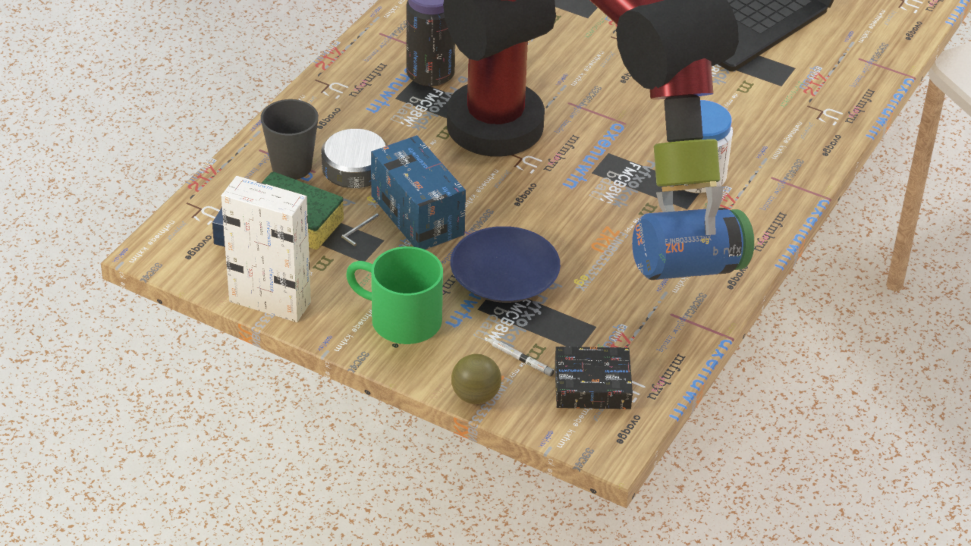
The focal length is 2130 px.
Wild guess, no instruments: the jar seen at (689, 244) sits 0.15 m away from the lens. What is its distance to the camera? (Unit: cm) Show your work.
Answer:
Actual size ≈ 7.5 cm
Endpoints: (690, 210), (696, 275)
Size in pixels = √((696 − 690)² + (275 − 210)²) = 65 px
Depth = focal length × actual size ÷ size in pixels = 2130 × 7.5 ÷ 65 = 245.8 cm
